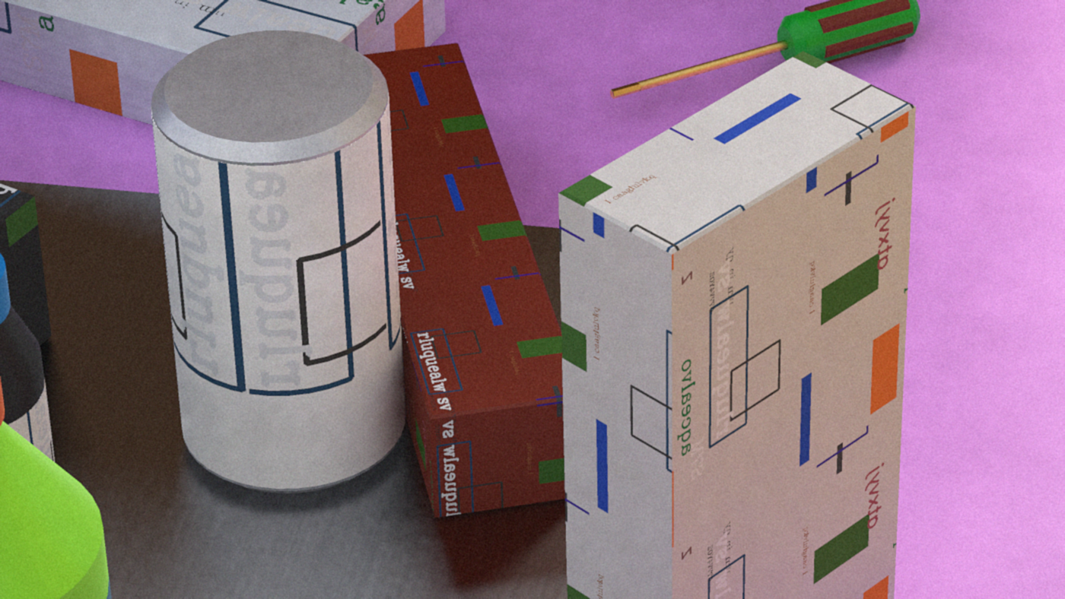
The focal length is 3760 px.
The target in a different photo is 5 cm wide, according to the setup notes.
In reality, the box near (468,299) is 4 cm wide.
